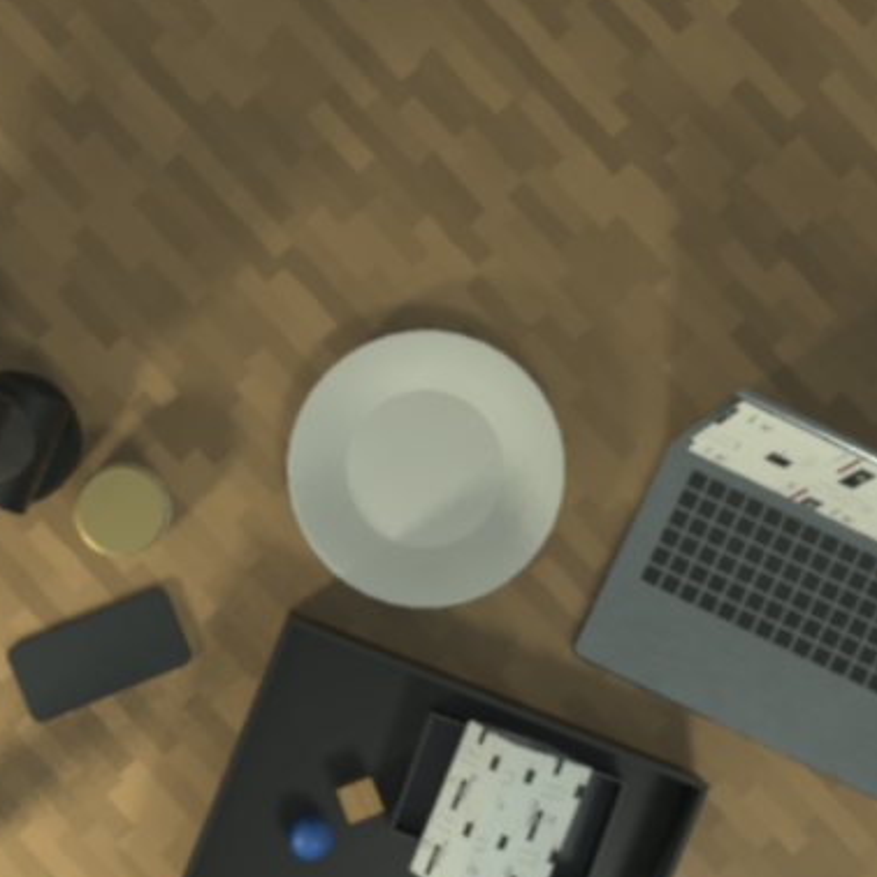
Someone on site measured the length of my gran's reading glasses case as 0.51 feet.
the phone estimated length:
0.5 feet
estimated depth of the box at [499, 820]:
6 feet
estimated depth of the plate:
6.3 feet
